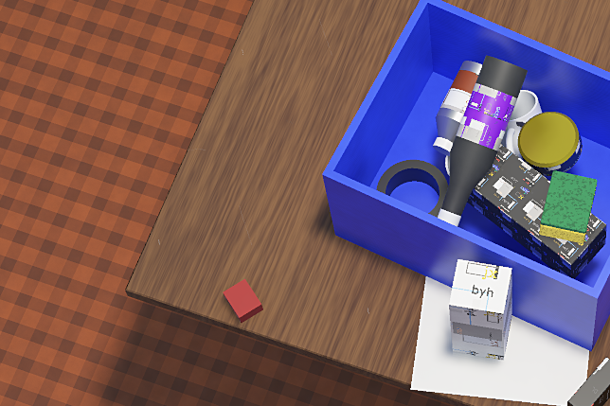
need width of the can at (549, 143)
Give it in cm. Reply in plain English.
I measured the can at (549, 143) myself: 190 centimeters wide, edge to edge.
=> I think there's been a mix-up: it looks like 8 centimeters, not 190 centimeters.
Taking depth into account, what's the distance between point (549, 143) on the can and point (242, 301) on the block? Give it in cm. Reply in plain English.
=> That's roughly 48 centimeters.
